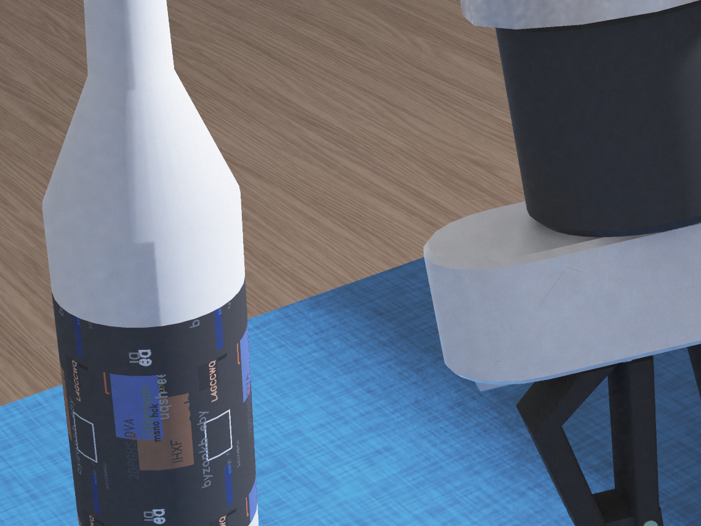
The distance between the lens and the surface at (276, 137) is 279 cm.
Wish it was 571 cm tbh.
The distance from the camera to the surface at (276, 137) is 279 cm.
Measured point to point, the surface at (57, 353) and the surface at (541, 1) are 182 cm apart.
